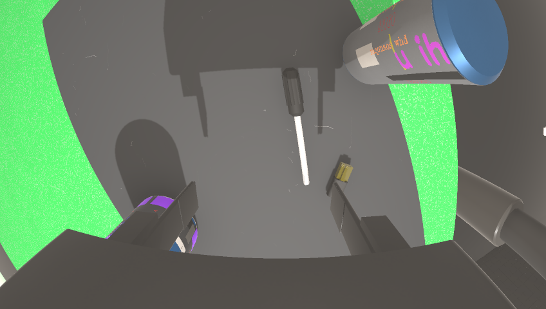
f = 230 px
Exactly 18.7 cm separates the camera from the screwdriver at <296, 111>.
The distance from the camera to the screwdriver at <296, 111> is 18.7 cm.
